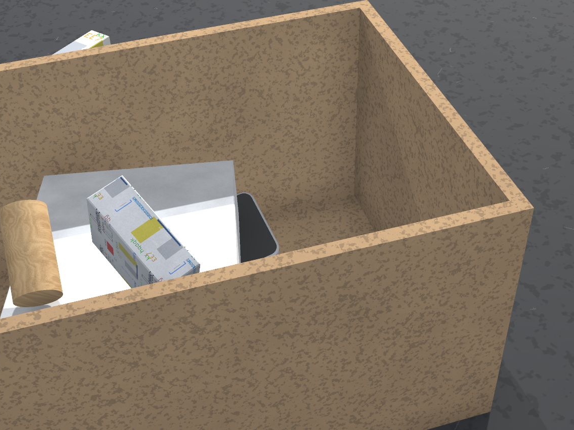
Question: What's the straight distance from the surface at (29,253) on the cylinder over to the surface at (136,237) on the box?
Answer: 91 millimetres

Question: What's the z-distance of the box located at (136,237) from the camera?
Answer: 546 millimetres

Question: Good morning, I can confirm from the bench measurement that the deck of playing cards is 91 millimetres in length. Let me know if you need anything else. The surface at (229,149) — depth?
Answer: 825 millimetres

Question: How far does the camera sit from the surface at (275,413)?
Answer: 622 millimetres

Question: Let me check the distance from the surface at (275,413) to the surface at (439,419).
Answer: 149 millimetres

